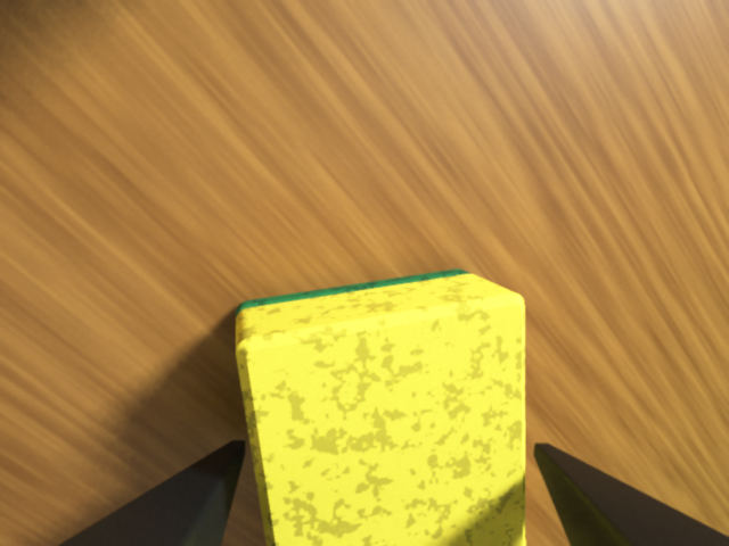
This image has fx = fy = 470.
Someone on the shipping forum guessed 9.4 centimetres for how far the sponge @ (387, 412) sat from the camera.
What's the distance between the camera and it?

Somewhere near 10.2 centimetres.

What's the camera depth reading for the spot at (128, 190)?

Its depth is about 10.8 centimetres.

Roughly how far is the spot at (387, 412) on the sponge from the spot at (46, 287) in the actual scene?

~8.2 centimetres

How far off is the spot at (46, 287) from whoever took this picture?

It's about 10.8 centimetres away.

